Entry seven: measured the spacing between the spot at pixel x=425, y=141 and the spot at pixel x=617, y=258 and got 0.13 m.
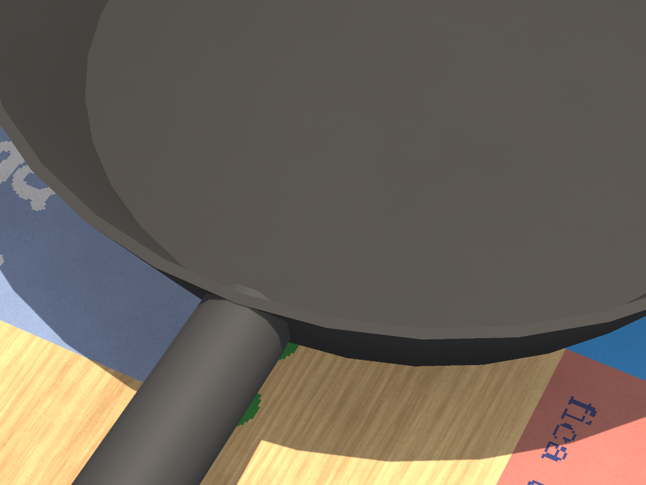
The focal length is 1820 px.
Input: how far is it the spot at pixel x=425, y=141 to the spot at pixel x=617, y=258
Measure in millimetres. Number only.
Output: 130
